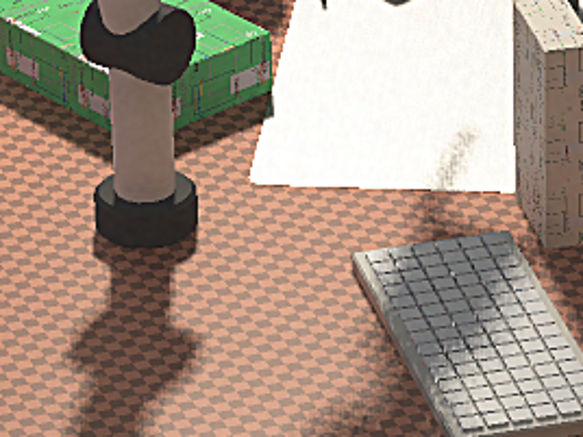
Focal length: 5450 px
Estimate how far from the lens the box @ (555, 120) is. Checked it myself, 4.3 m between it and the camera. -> 4.3 m
